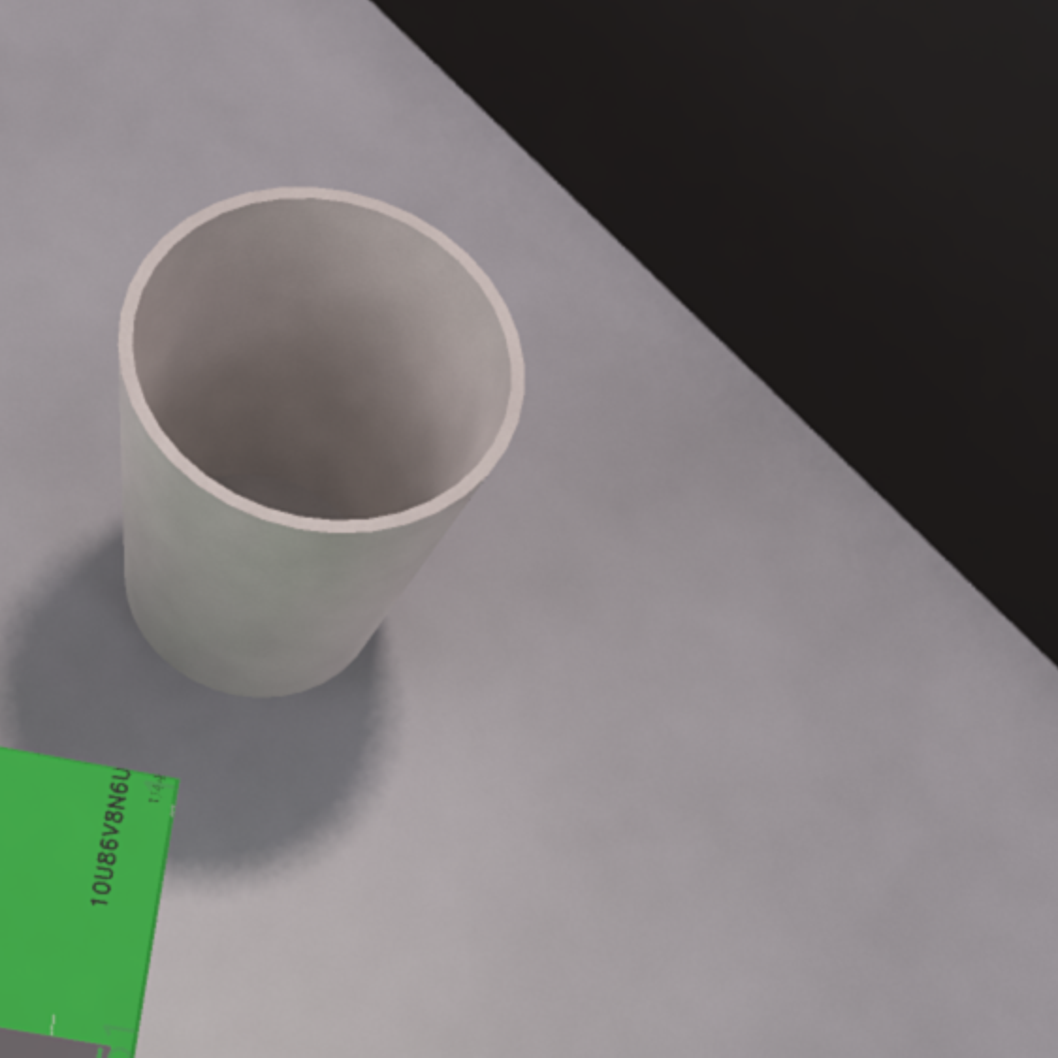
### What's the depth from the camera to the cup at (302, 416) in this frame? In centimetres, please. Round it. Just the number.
77

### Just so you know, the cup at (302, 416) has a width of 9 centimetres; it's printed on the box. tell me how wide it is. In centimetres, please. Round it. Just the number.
9

